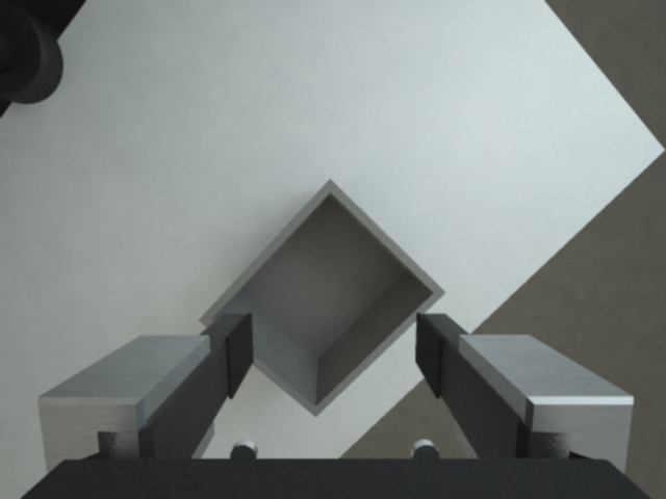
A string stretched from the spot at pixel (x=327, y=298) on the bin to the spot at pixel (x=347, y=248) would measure 0.07m.
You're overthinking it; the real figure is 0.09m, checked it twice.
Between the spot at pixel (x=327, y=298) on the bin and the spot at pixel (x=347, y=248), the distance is 0.09m.
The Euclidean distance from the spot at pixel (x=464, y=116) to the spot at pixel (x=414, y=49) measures 0.12m.
